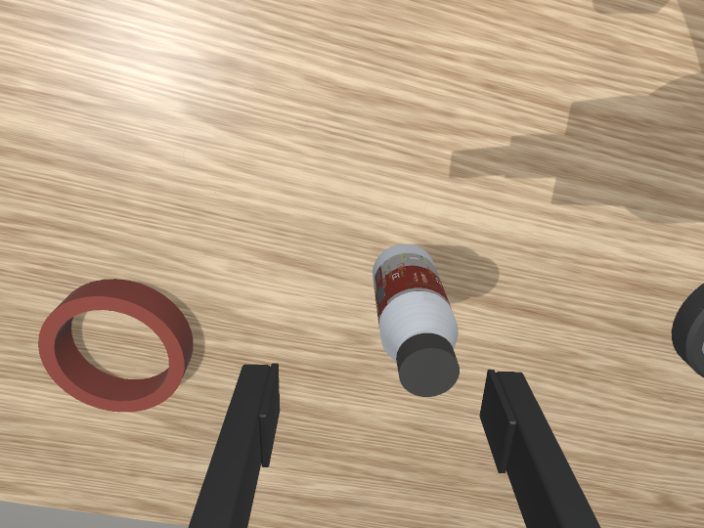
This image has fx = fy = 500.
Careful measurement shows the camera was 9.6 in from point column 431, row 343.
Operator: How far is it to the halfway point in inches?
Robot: 4.8
